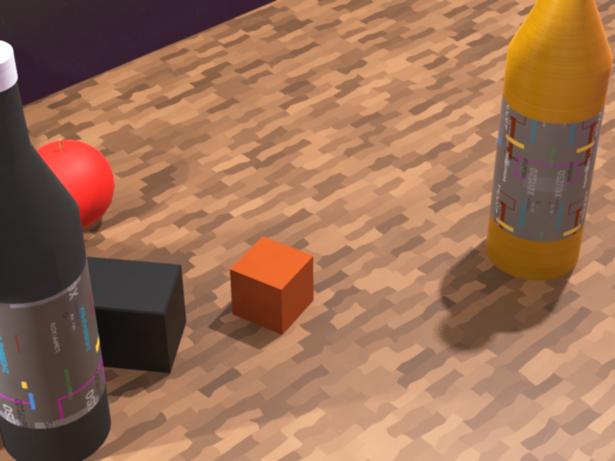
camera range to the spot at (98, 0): 130.2 cm
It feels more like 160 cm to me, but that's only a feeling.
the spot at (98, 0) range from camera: 130.2 cm
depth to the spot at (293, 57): 126.1 cm
